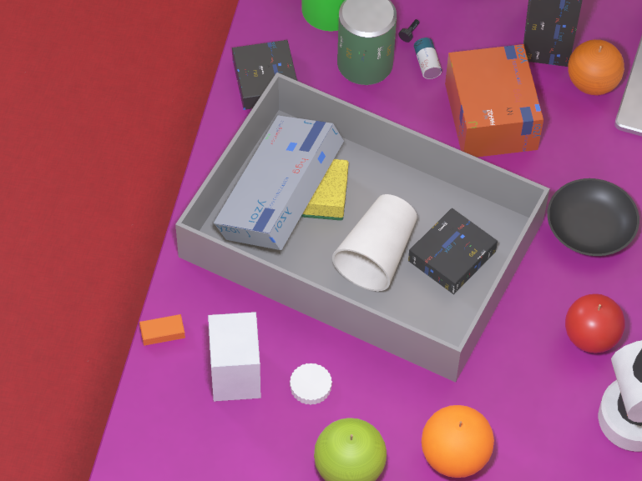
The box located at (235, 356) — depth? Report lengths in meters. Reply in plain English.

The box located at (235, 356) sits 2.24m from the camera.

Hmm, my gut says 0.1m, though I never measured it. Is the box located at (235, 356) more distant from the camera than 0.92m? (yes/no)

Yes

